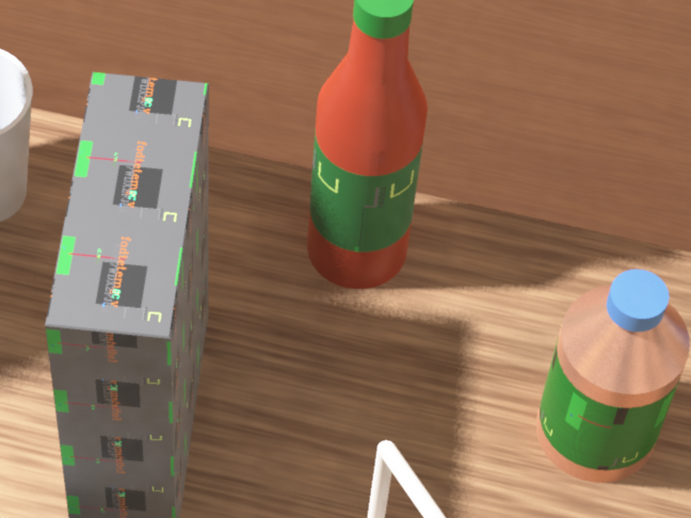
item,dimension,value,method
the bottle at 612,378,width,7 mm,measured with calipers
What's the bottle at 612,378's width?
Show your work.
7 mm can't be right, so I'll go by the picture.
Distance from the camera ≈ 113.9 cm
Edges: (553, 353), (672, 396)
Apparent size = √((672 - 553)² + (396 - 353)²) = 127 px
Focal length ≈ 2140 px
Physical size = distance from the camera · apparent size / focal length = 113.9 · 127 / 2140 = 6.8 cm
